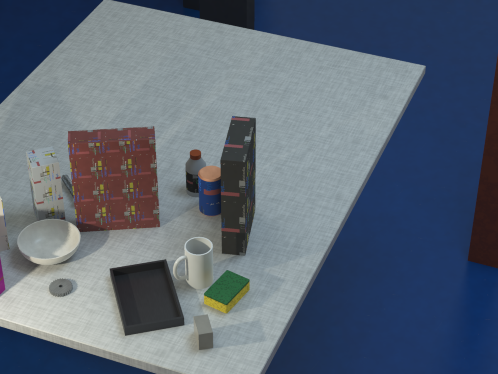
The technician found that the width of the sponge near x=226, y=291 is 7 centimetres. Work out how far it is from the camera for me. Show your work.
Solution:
Real size = 7.0 cm (as stated)
Edge pixels: (215, 281), (238, 302)
Size in the image = √((238 - 215)² + (302 - 281)²) = 31 px
Focal length ≈ 1240 px
Distance = focal length × real size / size in the image = 1240 × 7.0 / 31 = 280.0 cm
